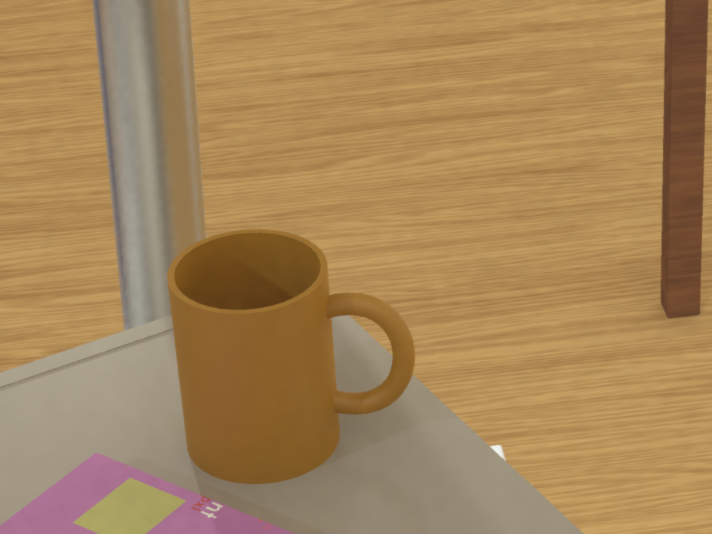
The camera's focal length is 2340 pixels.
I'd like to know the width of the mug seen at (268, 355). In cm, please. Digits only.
10.2
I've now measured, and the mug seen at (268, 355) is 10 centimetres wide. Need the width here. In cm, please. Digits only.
10
